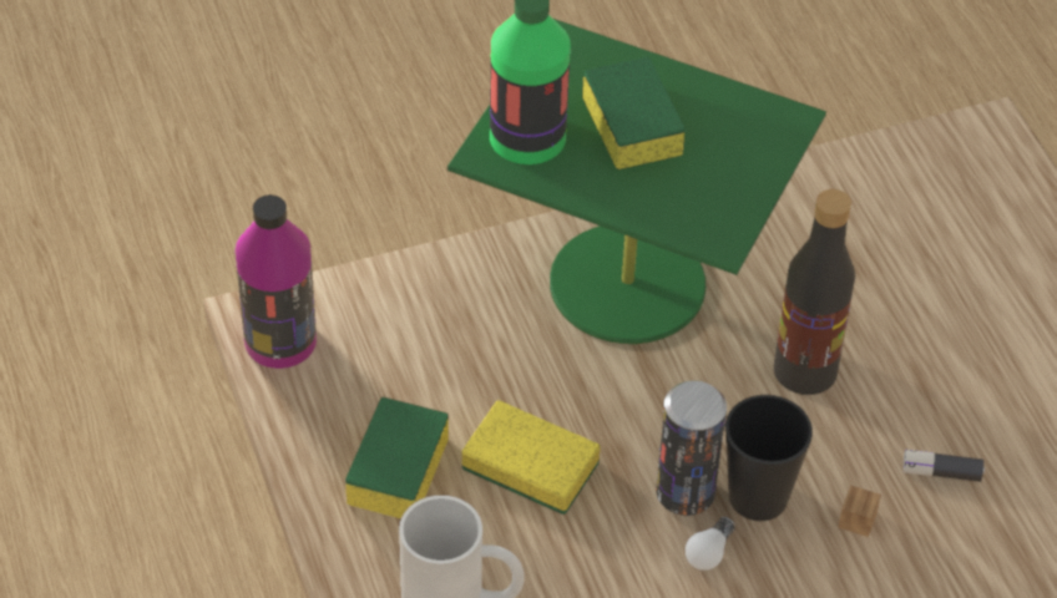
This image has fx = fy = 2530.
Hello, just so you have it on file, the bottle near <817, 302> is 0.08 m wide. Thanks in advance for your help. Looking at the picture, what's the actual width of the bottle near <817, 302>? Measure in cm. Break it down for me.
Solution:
Actual span = 8.0 cm (from the question)
Answer: 8.0 cm
